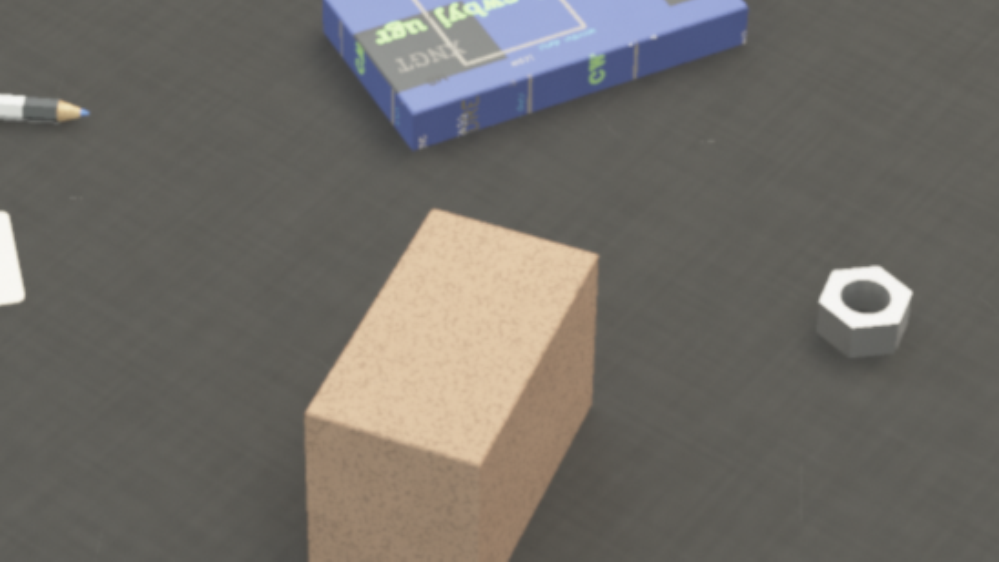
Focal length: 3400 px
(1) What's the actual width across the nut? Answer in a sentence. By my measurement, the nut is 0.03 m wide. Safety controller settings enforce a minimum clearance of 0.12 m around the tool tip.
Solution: Measured across, the nut comes to 0.03 m.
